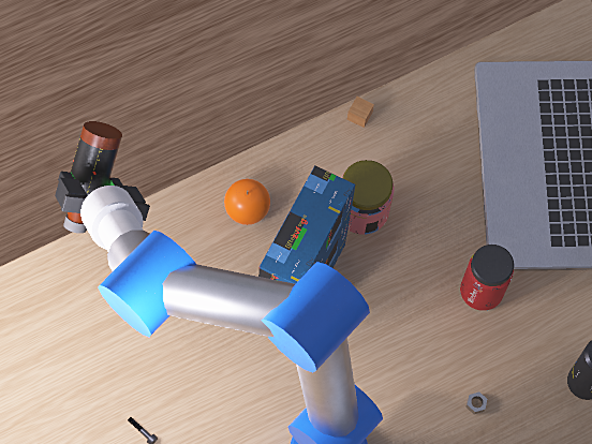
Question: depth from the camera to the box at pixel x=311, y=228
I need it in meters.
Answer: approx. 2.2 m

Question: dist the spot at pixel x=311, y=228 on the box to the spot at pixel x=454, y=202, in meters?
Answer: approx. 0.3 m

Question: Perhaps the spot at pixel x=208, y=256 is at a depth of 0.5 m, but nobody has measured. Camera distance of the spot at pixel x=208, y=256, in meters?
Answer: approx. 2.4 m

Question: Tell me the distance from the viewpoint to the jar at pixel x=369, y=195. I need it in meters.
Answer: approx. 2.3 m

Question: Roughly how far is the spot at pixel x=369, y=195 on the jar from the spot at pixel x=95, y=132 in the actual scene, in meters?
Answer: approx. 0.4 m

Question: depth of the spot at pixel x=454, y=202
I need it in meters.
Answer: approx. 2.5 m

